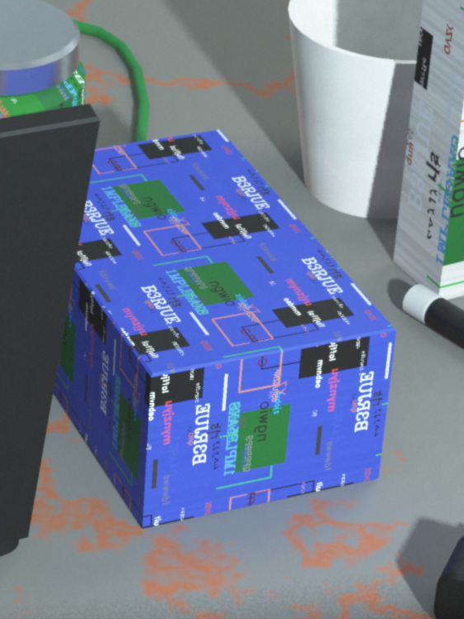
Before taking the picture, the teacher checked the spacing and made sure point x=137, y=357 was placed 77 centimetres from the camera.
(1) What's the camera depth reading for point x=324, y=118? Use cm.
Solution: 94.7 centimetres
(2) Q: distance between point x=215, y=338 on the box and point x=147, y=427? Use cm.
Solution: 3.5 centimetres
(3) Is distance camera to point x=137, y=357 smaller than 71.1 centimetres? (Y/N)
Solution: N
